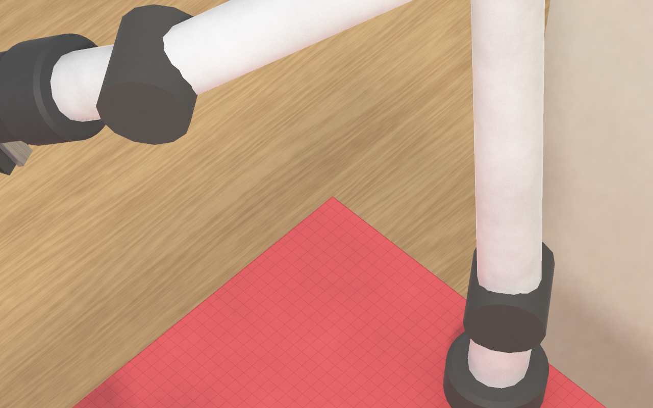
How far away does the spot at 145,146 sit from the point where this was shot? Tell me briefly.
That's 2.8 metres.
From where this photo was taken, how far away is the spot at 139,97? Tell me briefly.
Close to 1.37 metres.
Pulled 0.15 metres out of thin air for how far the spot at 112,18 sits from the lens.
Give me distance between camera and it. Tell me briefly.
2.92 metres or so.
